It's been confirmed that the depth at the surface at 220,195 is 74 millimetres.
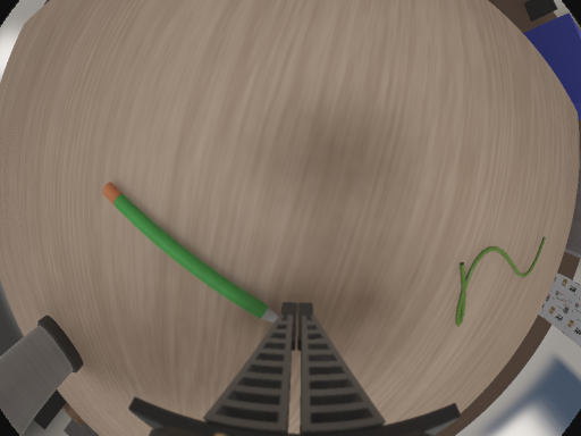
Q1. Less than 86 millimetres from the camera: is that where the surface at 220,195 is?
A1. yes

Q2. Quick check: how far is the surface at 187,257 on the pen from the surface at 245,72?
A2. 71 millimetres

